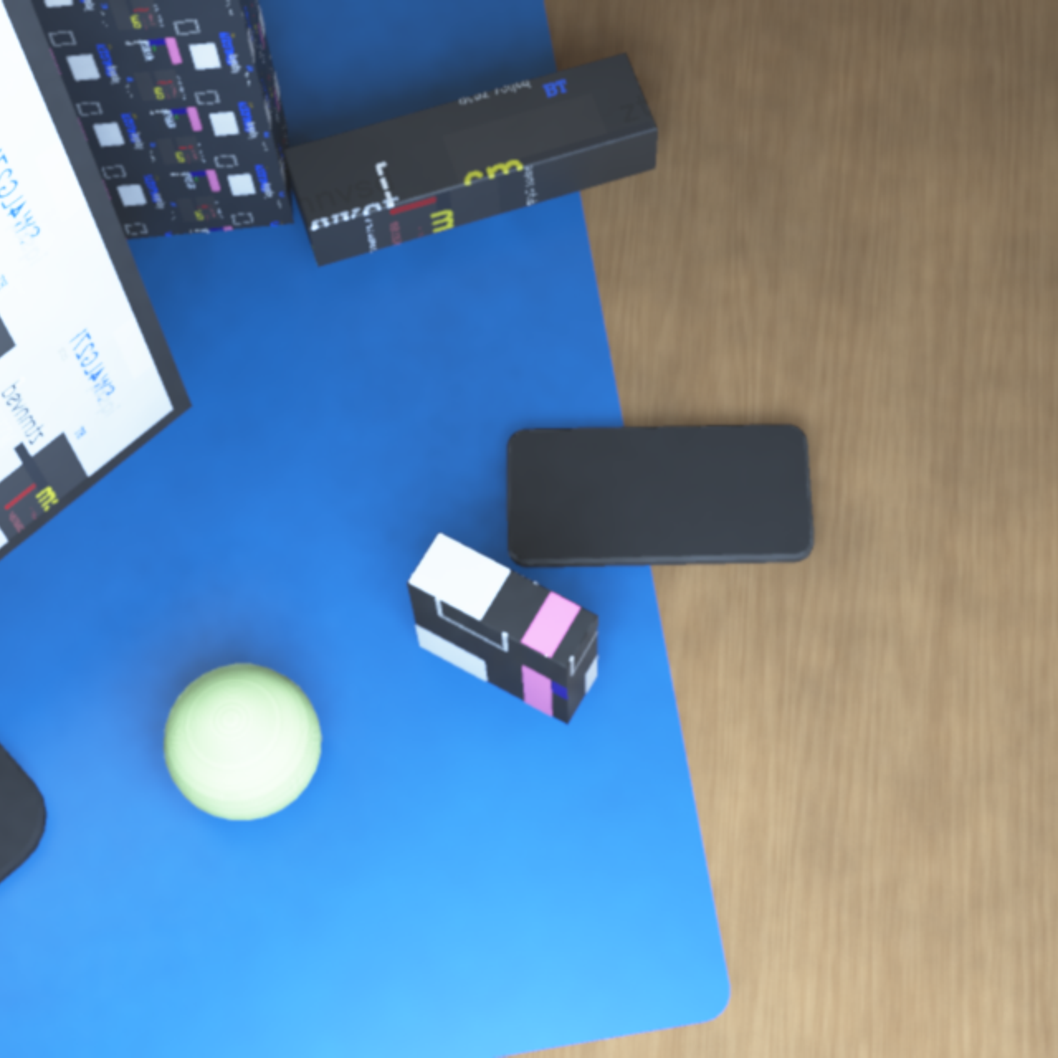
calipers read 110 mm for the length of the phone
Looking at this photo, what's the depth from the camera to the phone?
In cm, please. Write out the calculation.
Real span ~ 11.0 cm, as given
Edges: (508, 498), (811, 492)
Apparent span = sqrt((811 - 508)**2 + (498 - 492)**2) = 303 px
Focal length ~ 2070 px
Distance = focal length * real span / apparent span = 2070 * 11.0 / 303 = 75.1 cm
